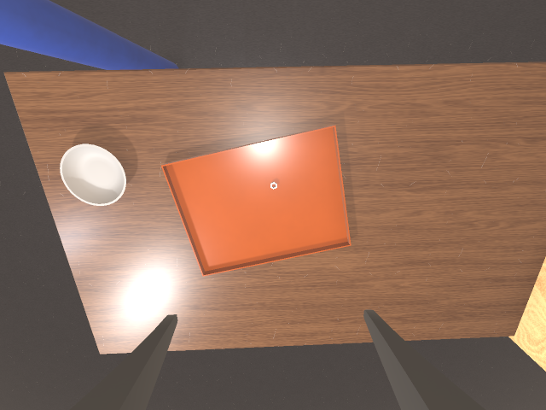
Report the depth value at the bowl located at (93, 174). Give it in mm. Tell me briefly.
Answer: Somewhere near 391 mm.
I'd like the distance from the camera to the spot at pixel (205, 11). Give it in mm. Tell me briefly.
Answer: That's 1010 mm.
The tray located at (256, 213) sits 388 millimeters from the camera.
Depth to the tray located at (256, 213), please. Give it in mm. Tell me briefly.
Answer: Depth: 388 mm.
